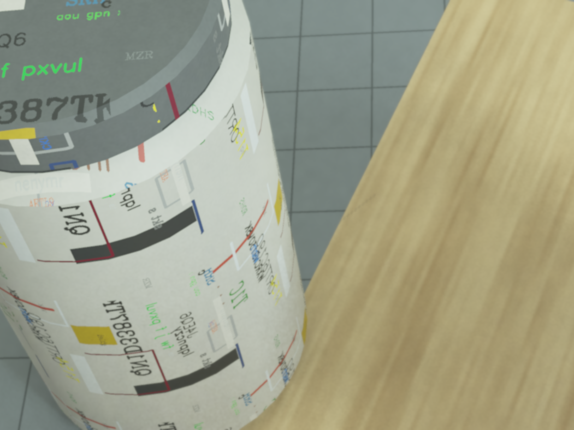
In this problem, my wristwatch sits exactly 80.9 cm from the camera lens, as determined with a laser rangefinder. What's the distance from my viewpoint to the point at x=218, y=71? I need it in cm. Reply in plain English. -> The depth is 26.5 cm.
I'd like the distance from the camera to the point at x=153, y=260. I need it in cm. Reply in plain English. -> Around 27.7 cm.
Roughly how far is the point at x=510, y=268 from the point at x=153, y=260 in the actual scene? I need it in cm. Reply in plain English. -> I'd say 14.3 cm.
